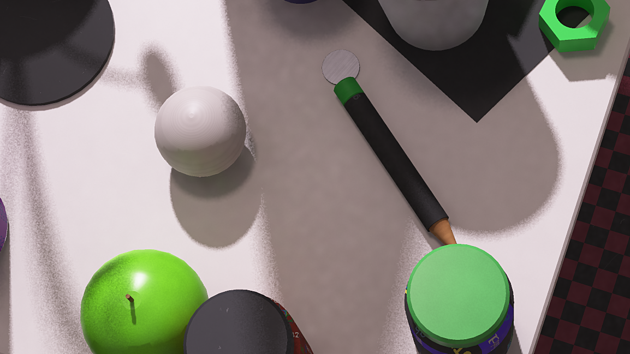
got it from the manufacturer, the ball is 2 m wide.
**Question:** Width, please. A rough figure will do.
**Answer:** Roughly 2 inches. The 2 m figure must have the wrong number or unit.

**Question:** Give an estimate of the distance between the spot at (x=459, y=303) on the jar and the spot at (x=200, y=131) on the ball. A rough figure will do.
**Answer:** 8 inches

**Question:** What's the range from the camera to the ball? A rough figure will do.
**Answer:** 36 inches

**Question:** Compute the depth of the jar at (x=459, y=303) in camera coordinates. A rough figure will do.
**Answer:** 33 inches

